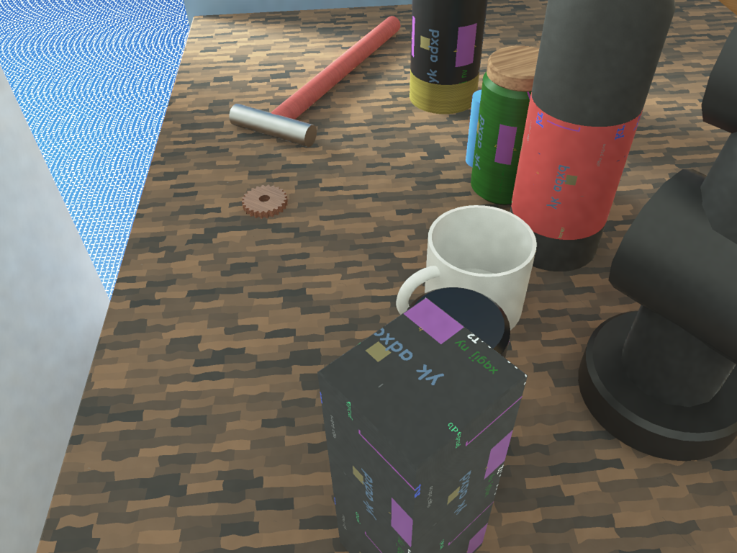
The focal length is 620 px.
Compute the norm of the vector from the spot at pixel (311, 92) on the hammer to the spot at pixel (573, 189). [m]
0.401 metres
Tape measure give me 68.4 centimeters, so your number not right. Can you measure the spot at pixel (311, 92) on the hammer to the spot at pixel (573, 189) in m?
0.684 metres
